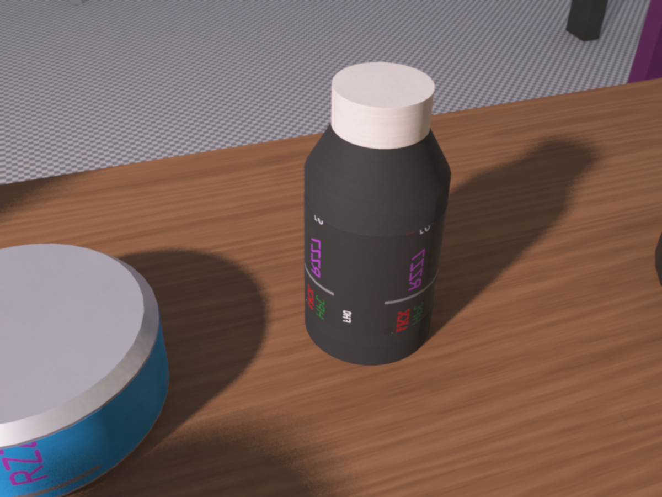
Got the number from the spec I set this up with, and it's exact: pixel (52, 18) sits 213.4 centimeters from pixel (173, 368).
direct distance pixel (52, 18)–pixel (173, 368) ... 213.4 centimeters
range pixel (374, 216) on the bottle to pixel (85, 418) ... 7.6 centimeters
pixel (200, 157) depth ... 28 centimeters
